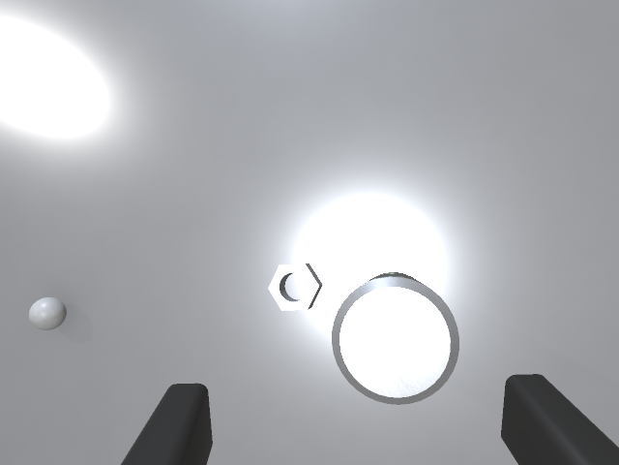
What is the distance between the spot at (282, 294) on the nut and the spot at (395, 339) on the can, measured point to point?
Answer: It comes to 14.5 centimetres.
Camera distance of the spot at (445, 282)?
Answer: Somewhere near 31 centimetres.
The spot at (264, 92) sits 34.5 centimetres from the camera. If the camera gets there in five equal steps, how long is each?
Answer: It works out to 6.9 centimetres.
